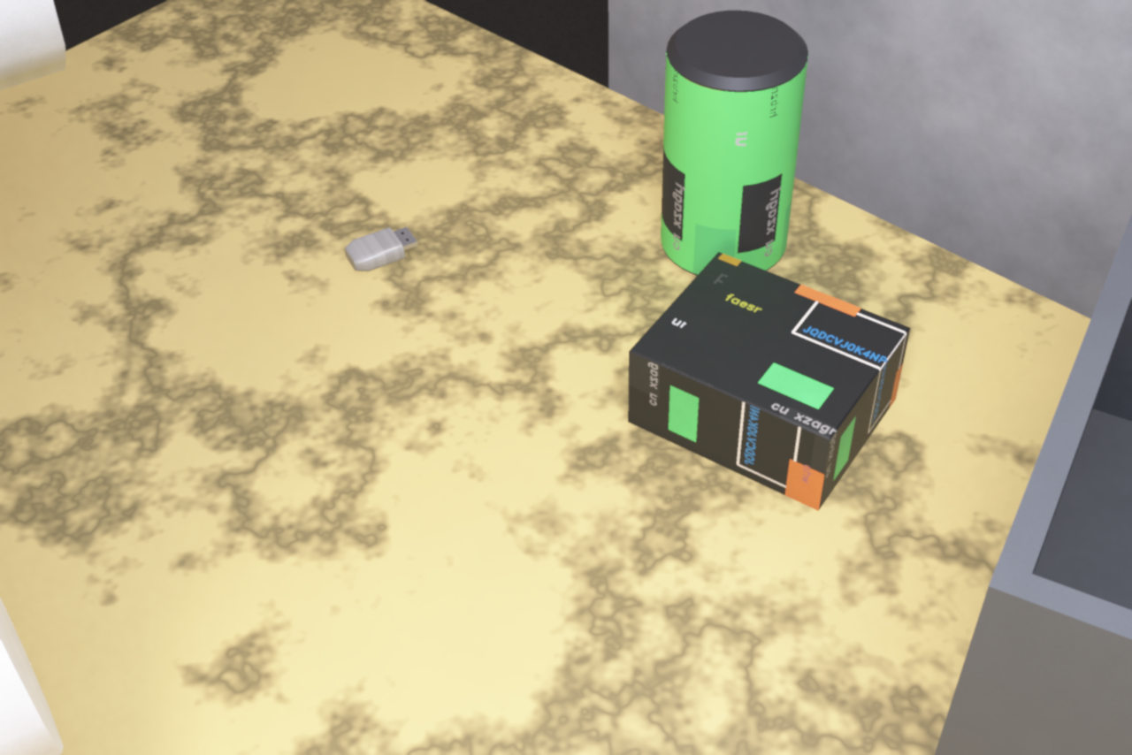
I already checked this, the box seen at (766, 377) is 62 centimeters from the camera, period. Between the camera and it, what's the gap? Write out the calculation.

Depth ~ 62.0 cm (given)
Answer: 62.0 cm
